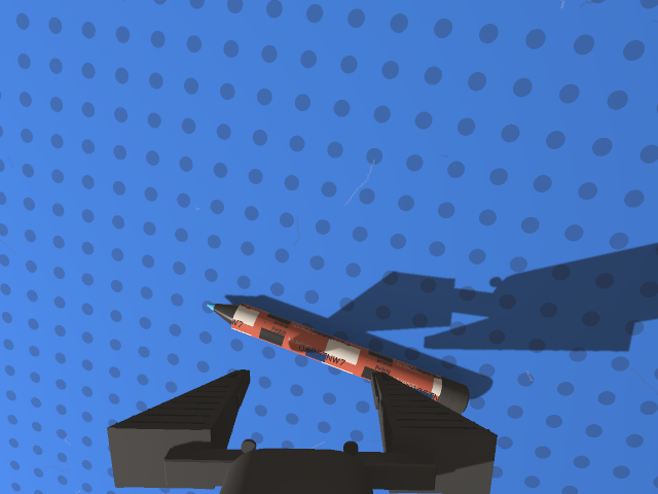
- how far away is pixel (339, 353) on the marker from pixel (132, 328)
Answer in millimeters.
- My estimate is 134 millimeters.
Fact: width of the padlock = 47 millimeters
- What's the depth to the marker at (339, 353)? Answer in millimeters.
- About 191 millimeters.
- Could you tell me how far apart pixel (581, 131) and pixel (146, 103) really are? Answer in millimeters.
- Approximately 217 millimeters.
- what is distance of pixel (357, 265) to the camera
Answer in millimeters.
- The depth is 194 millimeters.
